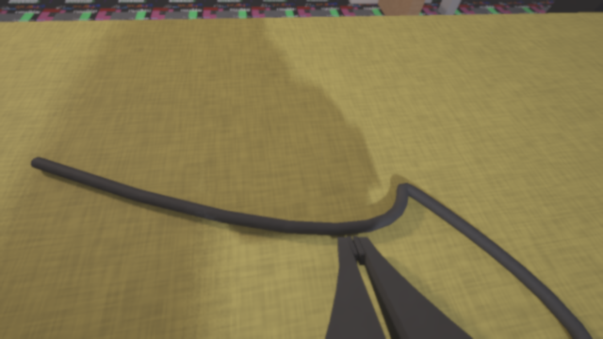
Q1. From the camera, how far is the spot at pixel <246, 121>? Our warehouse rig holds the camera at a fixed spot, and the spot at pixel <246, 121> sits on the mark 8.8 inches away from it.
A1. 8.8 inches

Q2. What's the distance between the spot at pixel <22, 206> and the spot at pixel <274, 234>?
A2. 6.6 inches

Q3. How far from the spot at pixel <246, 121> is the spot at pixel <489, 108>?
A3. 9.4 inches

